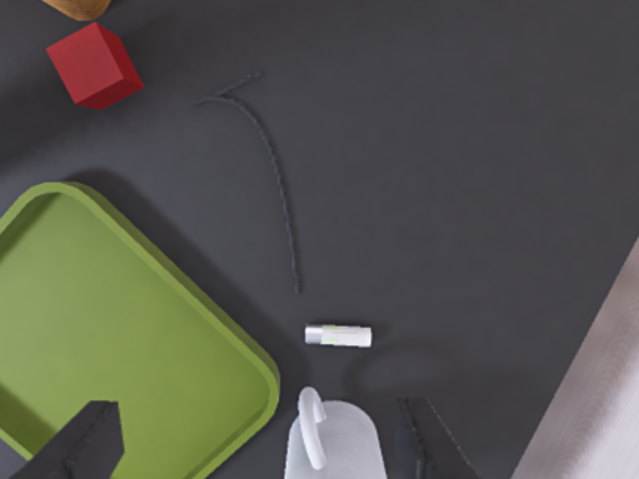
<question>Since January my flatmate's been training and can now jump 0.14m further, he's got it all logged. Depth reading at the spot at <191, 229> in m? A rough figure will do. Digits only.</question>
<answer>0.36</answer>
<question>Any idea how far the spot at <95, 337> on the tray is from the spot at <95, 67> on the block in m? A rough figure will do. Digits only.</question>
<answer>0.2</answer>
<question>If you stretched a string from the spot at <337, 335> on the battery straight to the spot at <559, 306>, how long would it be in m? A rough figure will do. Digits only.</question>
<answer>0.17</answer>
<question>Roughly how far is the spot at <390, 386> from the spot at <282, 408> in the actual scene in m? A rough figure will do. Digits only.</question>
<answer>0.09</answer>
